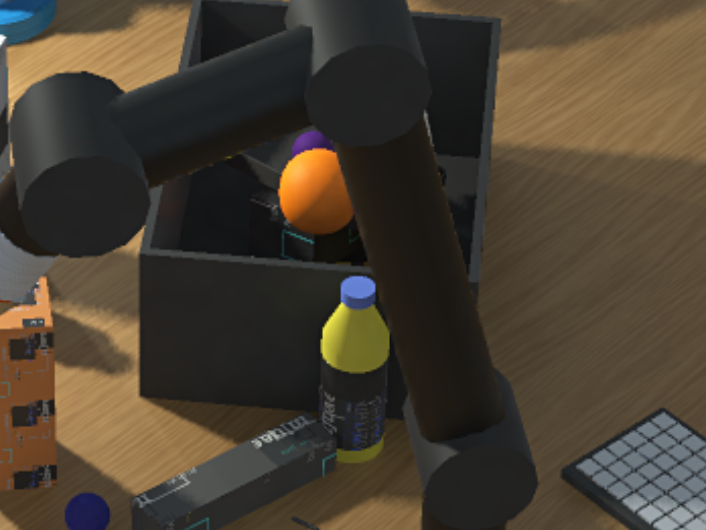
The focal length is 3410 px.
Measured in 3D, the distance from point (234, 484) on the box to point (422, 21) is 0.6 meters.
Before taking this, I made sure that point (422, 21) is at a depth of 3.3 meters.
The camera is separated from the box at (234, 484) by 3 meters.
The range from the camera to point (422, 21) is 3.3 meters.
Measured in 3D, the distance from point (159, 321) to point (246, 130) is 0.6 meters.
